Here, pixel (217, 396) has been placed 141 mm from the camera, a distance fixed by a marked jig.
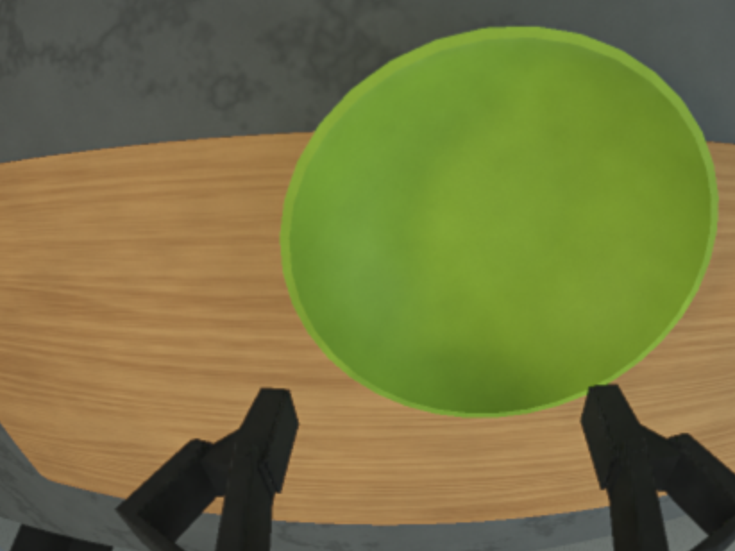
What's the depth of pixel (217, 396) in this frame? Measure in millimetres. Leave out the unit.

141

